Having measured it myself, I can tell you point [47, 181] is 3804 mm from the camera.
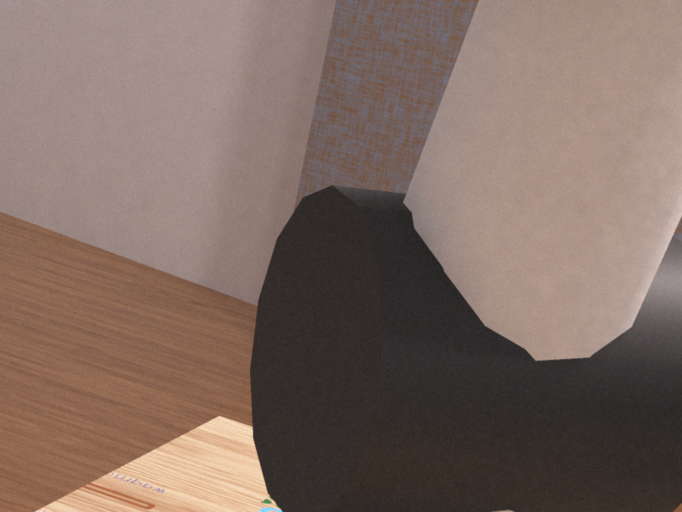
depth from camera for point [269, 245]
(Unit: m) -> about 3.591 meters
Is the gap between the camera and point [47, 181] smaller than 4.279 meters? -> yes
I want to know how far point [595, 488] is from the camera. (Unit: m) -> about 0.531 meters
